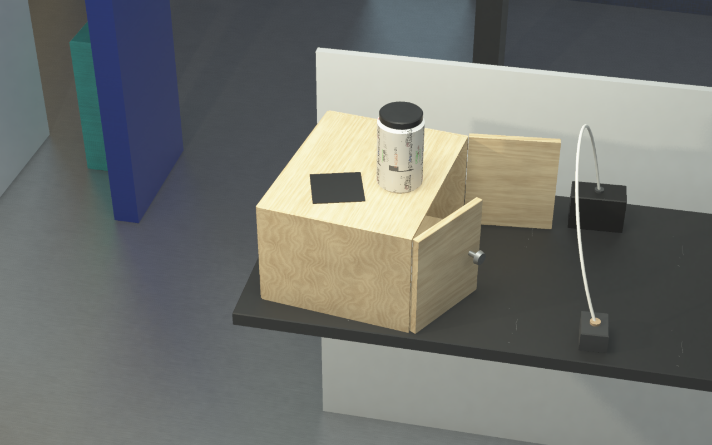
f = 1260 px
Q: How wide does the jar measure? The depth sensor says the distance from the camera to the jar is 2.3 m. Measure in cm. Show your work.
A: Distance from the camera ~ 230.0 cm (from the question)
Endpoints: (376, 146), (423, 148)
Apparent size = sqrt((423 - 376)**2 + (148 - 146)**2) = 47 px
Real size = distance from the camera * apparent size / focal length = 230.0 * 47 / 1260 = 8.6 cm
